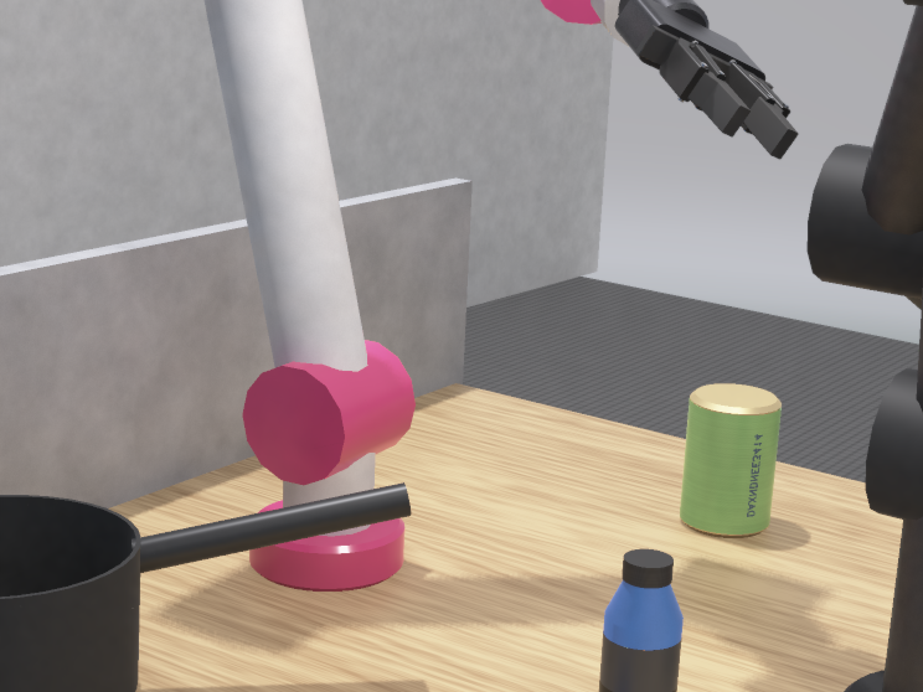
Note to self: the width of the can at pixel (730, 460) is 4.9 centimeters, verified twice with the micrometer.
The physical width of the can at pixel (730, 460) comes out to 4.9 centimeters.
